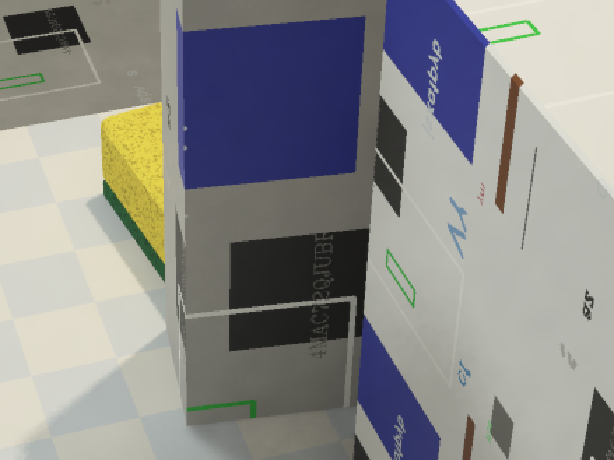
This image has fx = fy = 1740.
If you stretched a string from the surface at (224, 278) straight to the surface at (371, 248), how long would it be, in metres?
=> 0.053
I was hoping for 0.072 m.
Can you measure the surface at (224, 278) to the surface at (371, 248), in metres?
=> 0.053
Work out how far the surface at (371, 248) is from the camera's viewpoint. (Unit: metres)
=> 0.367
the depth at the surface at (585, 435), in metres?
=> 0.289
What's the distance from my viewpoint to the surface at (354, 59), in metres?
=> 0.376
